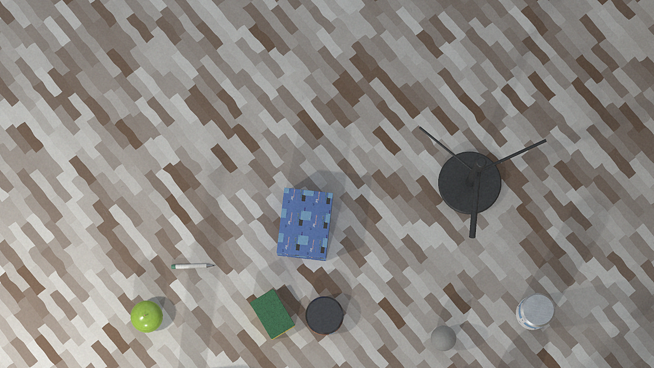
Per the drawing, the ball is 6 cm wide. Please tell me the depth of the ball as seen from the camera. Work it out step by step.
True size = 6.0 cm (your figure)
Edge pixels: (430, 338), (456, 338)
Apparent size = 456 - 430 = 26 px
Focal length ≈ 1580 px
Distance = focal length * true size / apparent size = 1580 * 6.0 / 26 = 364.6 cm
